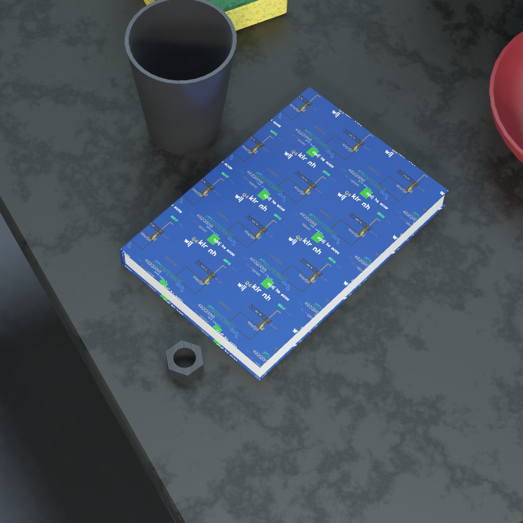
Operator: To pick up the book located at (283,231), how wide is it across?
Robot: 14.7 centimeters
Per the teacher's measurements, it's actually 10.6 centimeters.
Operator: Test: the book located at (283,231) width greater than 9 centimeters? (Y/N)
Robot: Y
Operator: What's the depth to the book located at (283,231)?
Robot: 86.9 centimeters
